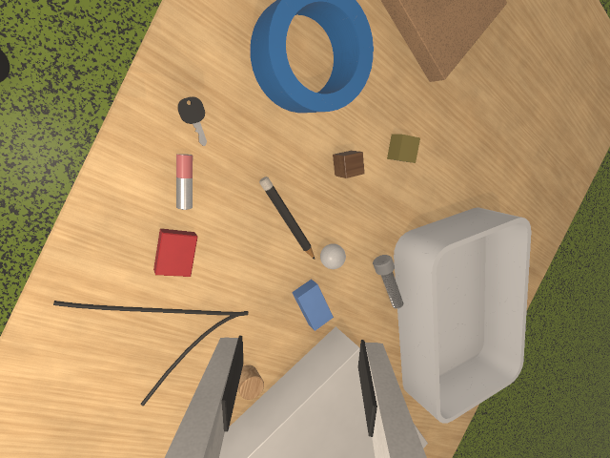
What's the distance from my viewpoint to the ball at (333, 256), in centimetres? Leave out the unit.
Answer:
42.8
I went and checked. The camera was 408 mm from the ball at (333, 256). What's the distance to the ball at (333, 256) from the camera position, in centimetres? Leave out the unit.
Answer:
40.8
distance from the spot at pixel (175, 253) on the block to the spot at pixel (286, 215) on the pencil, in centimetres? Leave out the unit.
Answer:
11.4
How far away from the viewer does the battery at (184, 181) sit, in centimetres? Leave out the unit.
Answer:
33.2
